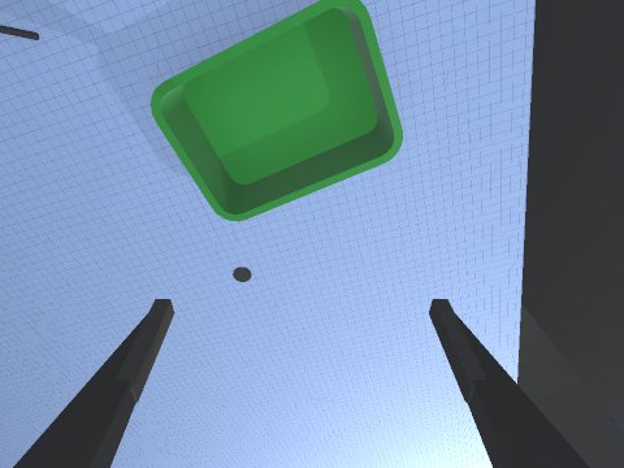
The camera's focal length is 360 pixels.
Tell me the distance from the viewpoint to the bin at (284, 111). about 11.6 in
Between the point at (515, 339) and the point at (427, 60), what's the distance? about 14.5 in
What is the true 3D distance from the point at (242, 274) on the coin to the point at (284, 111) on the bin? about 7.1 in
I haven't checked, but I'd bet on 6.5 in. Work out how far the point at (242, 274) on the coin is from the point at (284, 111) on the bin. about 7.1 in
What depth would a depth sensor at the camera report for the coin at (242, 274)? about 15.1 in
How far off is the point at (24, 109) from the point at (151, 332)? about 11.1 in
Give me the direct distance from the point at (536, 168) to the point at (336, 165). about 32.5 in
